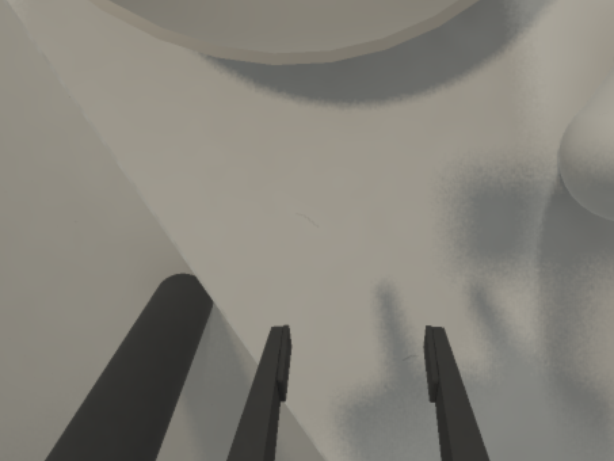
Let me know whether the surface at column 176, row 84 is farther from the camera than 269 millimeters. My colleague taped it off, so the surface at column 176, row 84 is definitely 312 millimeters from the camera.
Yes.
